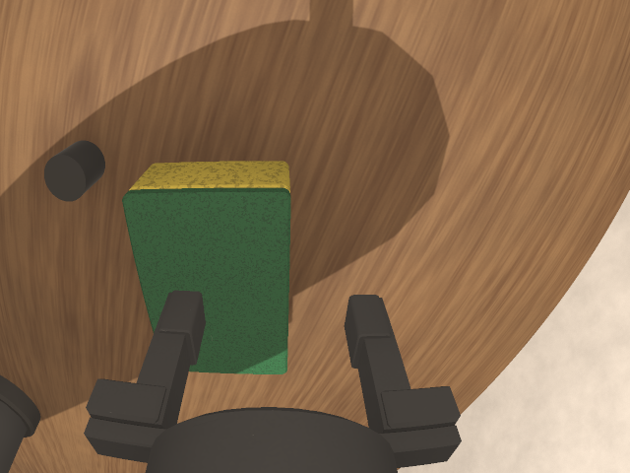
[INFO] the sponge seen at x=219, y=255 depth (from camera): 144 mm
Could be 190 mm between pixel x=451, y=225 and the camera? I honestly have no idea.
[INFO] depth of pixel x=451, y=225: 191 mm
